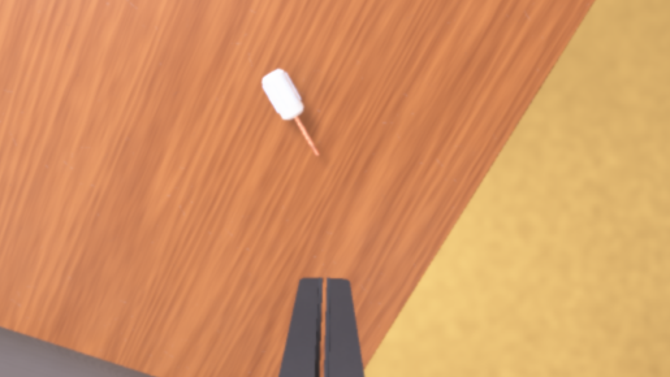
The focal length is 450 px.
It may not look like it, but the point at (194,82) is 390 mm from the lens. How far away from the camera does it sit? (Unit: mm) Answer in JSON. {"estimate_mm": 390}
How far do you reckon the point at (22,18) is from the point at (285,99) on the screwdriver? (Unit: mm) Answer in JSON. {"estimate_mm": 221}
